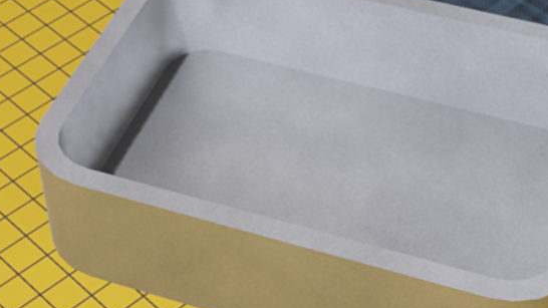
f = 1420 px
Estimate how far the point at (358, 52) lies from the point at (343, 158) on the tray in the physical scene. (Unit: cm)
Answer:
3.2 cm.
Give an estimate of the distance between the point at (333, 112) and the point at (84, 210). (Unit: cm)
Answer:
8.7 cm.
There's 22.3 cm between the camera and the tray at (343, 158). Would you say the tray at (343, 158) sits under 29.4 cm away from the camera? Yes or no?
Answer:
Yes.
